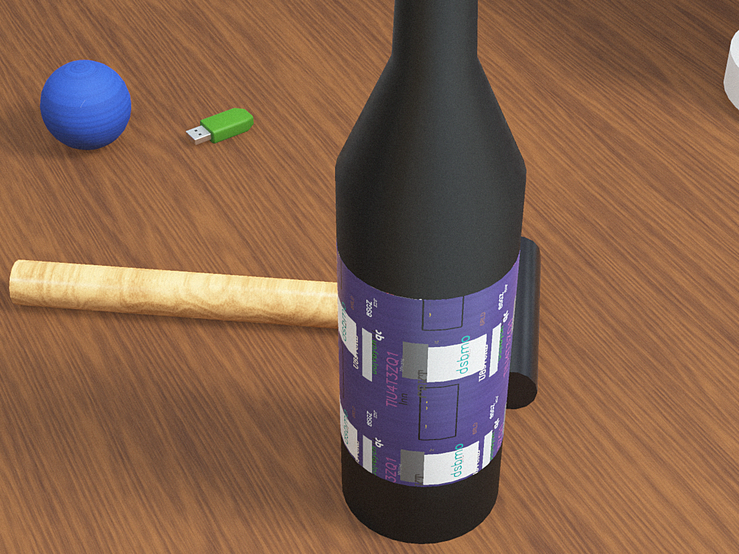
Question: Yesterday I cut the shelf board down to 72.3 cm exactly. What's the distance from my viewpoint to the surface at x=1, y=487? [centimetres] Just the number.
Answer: 65.8

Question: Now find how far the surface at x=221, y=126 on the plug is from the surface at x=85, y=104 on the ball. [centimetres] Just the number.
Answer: 8.9

